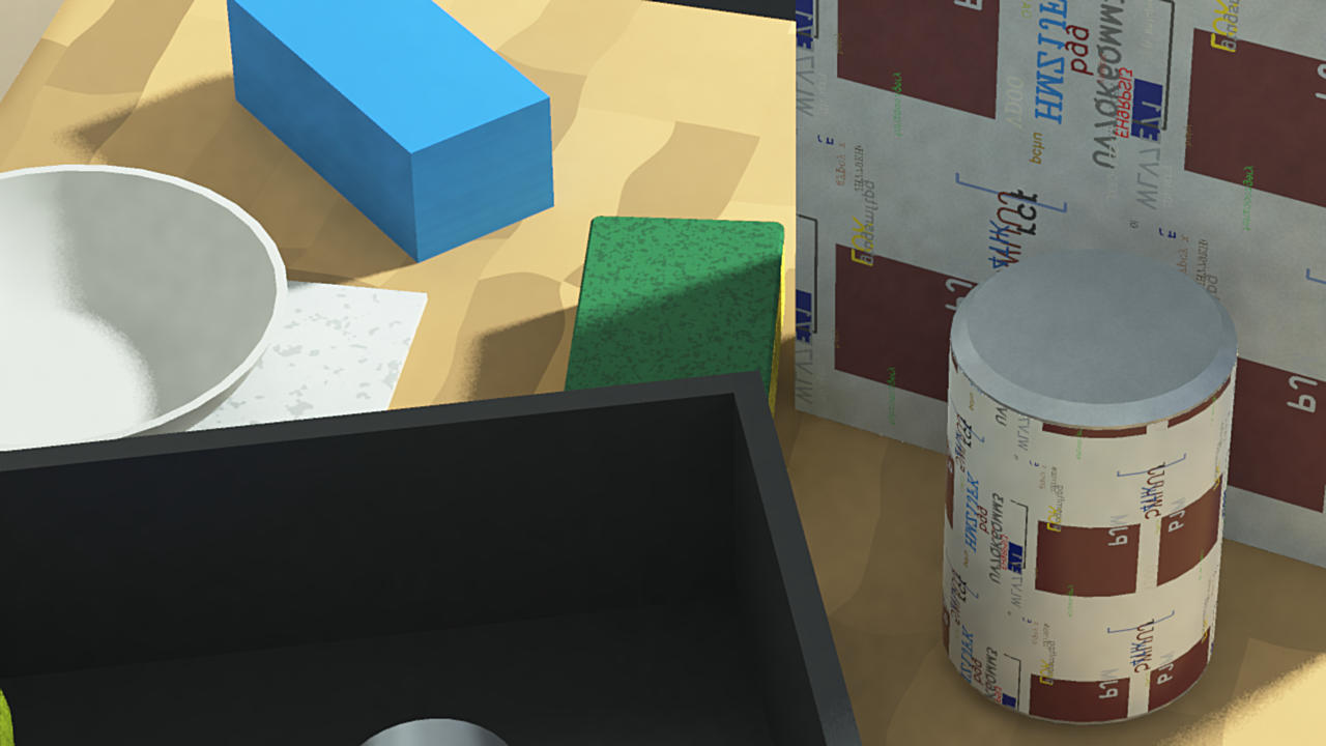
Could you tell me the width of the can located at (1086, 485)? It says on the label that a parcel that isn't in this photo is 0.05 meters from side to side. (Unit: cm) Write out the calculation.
Distance ~ 112.4 cm
Edges: (946, 476), (1225, 498)
Size in pixels = sqrt((1225 - 946)**2 + (498 - 476)**2) = 280 px
Focal length ~ 4290 px
Physical size = distance * size in pixels / focal length = 112.4 * 280 / 4290 = 7.3 cm
